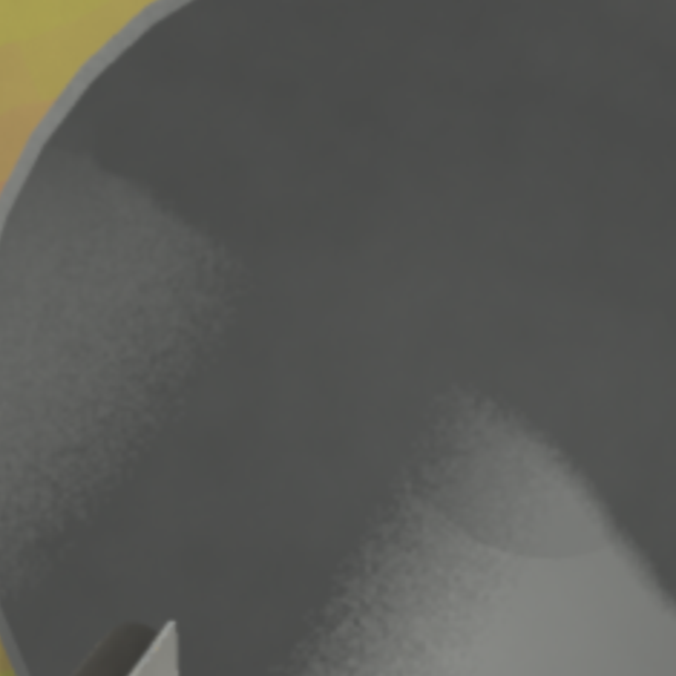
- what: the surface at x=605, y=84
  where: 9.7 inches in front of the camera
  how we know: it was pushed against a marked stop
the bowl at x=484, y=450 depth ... 12.1 inches
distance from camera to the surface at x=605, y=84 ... 9.7 inches
